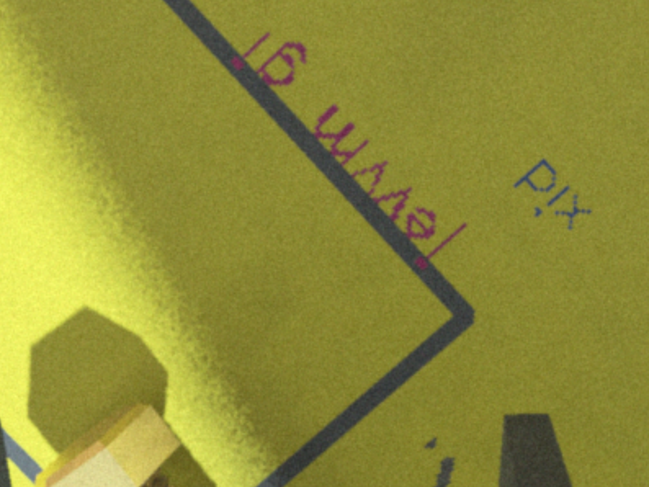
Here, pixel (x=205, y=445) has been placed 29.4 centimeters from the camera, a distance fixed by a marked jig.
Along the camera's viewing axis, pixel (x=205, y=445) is 29.4 centimeters out.
